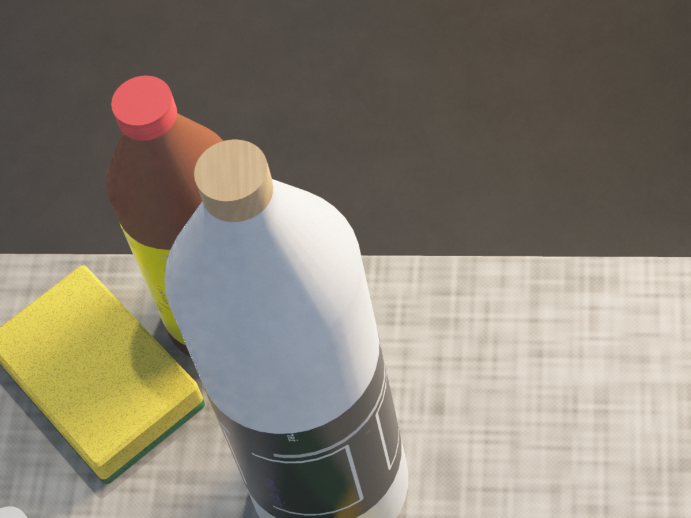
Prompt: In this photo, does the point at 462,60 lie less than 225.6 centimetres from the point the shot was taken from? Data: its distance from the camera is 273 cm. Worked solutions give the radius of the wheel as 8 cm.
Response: No

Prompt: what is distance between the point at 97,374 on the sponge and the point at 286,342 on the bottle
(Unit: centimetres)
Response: It comes to 35.7 centimetres.

